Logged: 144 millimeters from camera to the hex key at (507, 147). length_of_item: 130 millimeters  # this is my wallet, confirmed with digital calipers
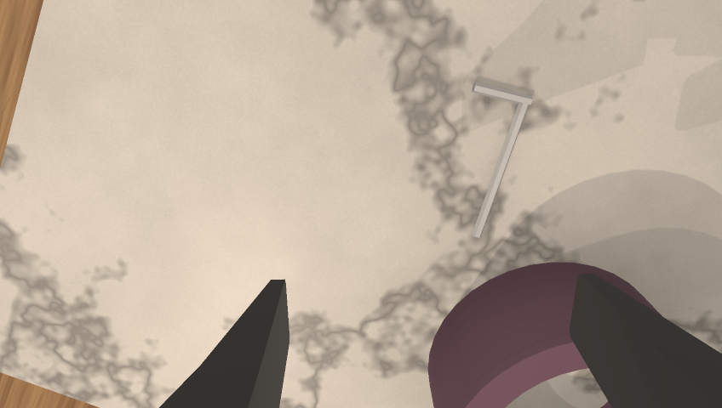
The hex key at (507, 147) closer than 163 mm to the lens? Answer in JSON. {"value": true}
